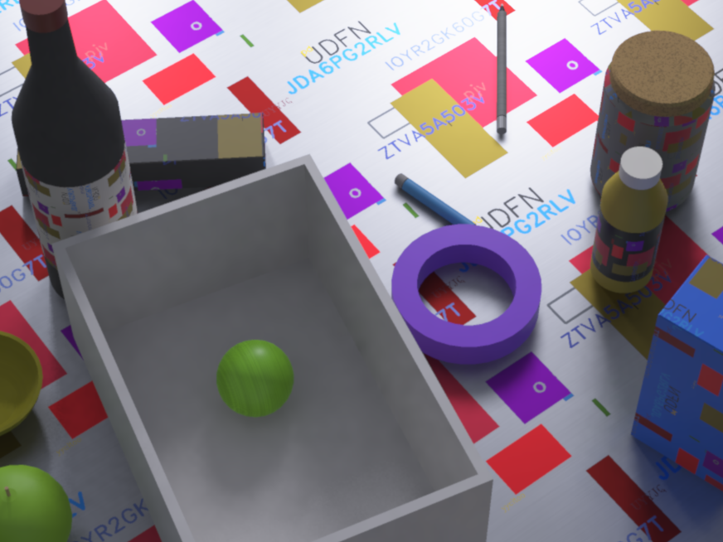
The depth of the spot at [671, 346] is 1.22 m.
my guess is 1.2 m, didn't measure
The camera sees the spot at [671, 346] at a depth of 1.22 m.
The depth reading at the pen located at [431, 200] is 1.45 m.
